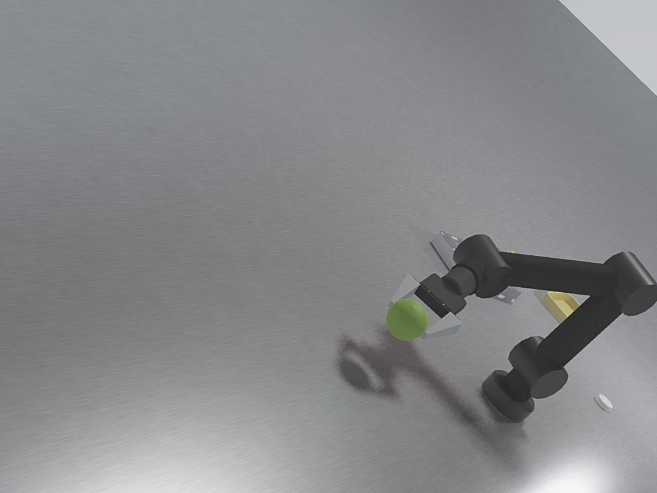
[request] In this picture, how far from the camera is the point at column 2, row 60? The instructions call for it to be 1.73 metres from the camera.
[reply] 2.09 metres
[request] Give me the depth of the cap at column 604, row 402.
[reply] 2.78 metres
